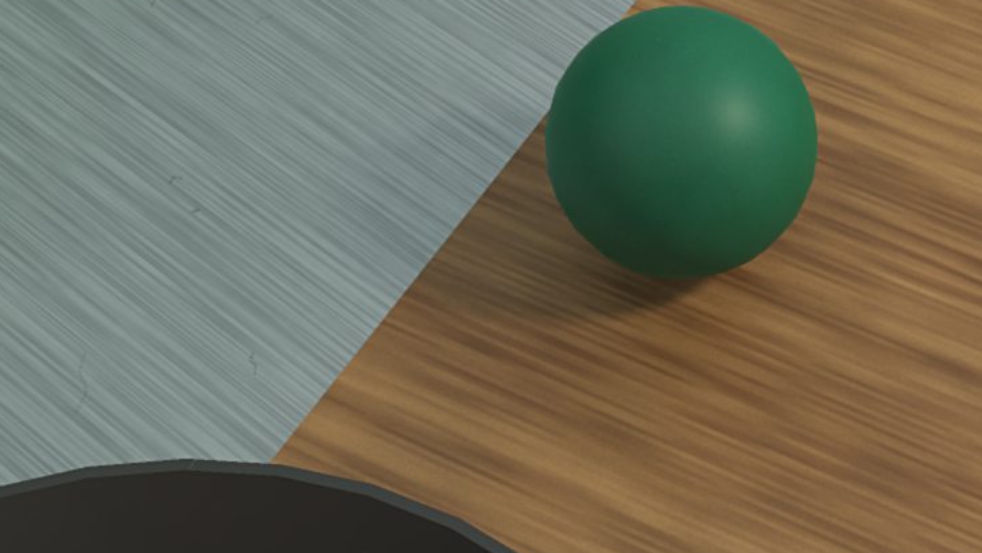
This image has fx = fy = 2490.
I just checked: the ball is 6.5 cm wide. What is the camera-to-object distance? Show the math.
True span = 6.5 cm (from the question)
Endpoints: (585, 238), (777, 46)
Apparent span = √((777 - 585)² + (238 - 46)²) = 272 px
Depth = focal length × true span / apparent span = 2490 × 6.5 / 272 = 59.5 cm
